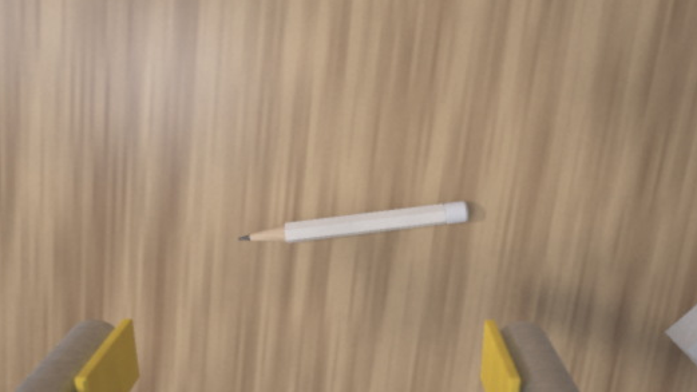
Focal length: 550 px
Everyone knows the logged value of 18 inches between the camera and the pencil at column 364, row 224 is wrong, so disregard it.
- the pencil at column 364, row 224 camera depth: 8 inches.
